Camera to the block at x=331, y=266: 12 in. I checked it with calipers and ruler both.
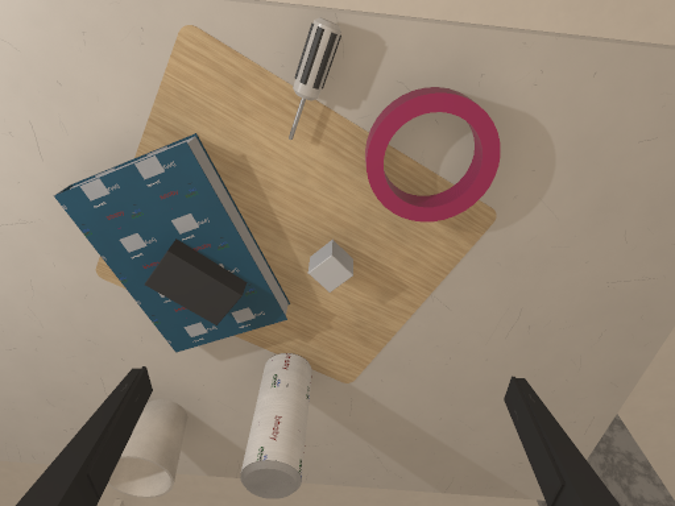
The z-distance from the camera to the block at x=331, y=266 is 12 in.
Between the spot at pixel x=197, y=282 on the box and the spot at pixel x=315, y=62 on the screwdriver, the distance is 6.5 in.
